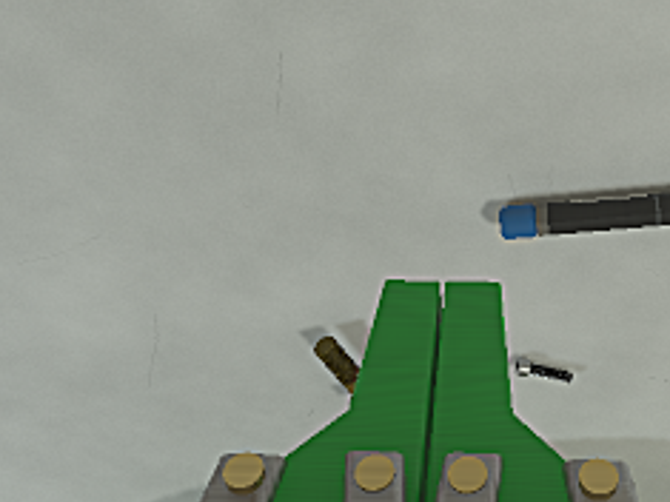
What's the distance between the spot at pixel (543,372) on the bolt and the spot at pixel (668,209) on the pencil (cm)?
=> 8.6
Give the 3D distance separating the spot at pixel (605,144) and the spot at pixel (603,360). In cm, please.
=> 9.5
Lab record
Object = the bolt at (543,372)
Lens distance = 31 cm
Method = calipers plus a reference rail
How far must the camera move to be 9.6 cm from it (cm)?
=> 21.4
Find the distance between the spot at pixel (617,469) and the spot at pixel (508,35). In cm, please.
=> 14.2
